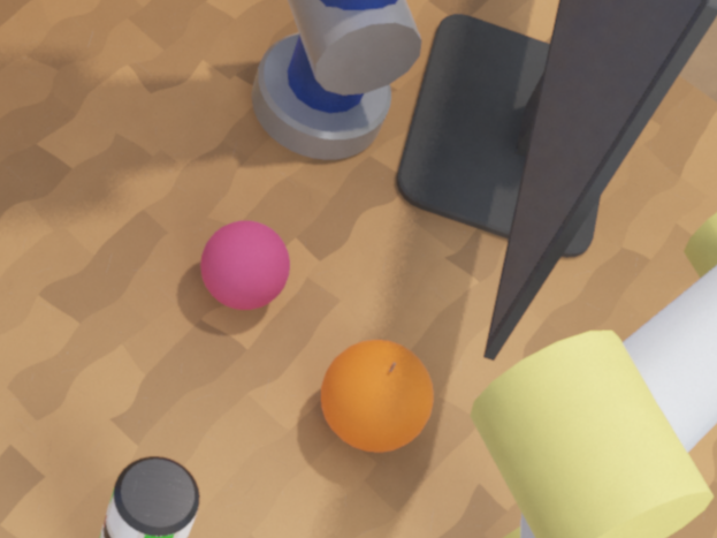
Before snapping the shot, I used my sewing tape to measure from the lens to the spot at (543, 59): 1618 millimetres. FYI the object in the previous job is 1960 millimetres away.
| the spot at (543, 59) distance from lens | 1618 millimetres. |
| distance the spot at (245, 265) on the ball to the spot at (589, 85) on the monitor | 319 millimetres. |
